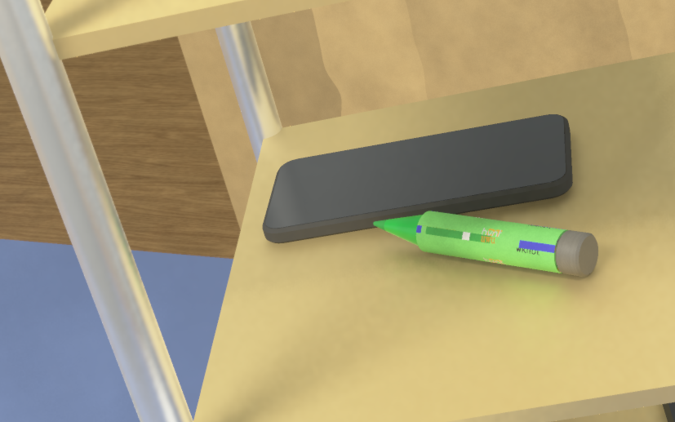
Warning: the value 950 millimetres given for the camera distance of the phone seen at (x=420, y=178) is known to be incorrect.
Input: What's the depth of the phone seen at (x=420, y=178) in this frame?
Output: About 762 millimetres
